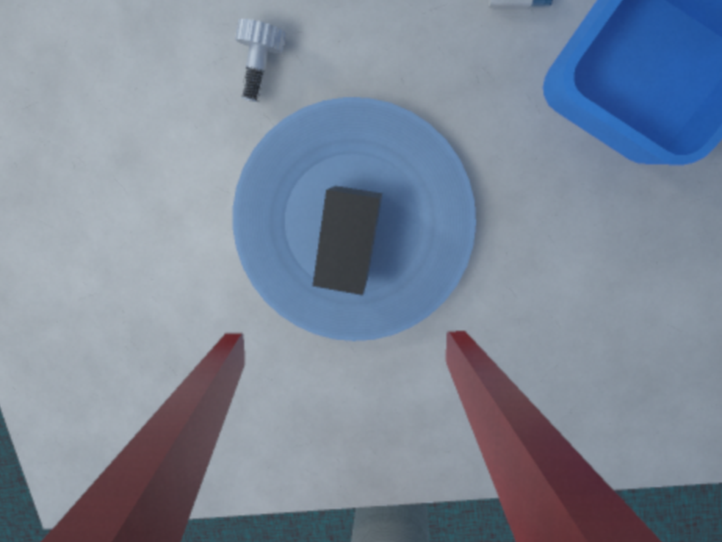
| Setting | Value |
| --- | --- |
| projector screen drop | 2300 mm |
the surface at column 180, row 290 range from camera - 468 mm
